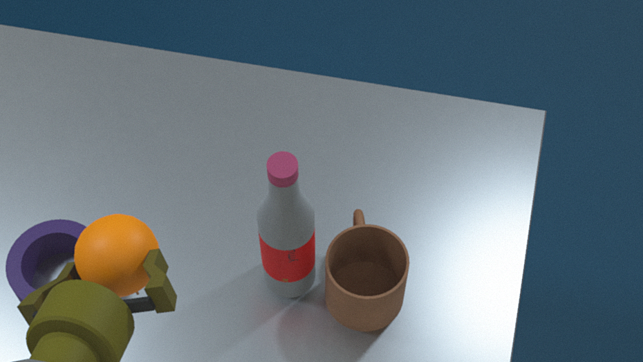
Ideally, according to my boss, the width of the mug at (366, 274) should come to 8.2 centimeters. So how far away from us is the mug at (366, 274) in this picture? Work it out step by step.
Physical span ≈ 9.4 cm
Opposite edges: (325, 264), (406, 278)
Apparent span = √((406 - 325)² + (278 - 264)²) = 82 px
Focal length ≈ 1000 px
Depth = focal length × physical span / apparent span = 1000 × 9.4 / 82 = 114.6 cm
